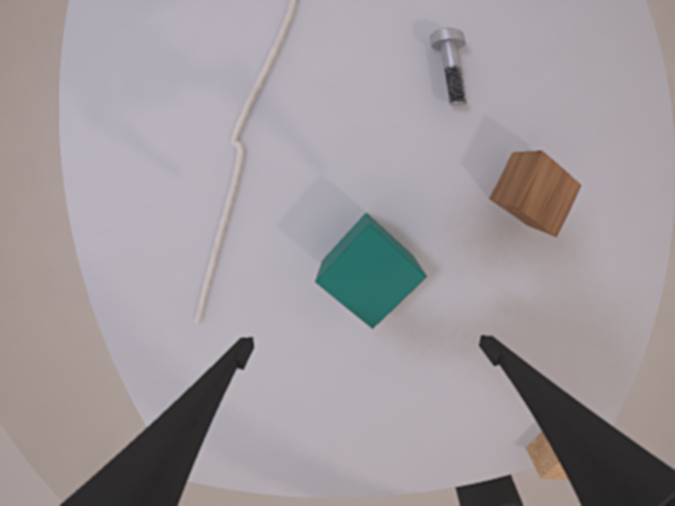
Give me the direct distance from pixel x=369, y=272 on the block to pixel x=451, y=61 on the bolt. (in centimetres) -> 13.7
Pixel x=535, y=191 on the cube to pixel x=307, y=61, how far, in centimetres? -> 16.3
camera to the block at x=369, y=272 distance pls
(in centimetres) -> 16.3
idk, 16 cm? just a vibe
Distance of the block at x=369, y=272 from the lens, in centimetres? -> 16.3
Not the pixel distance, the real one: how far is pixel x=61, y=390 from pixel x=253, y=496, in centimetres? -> 131.5
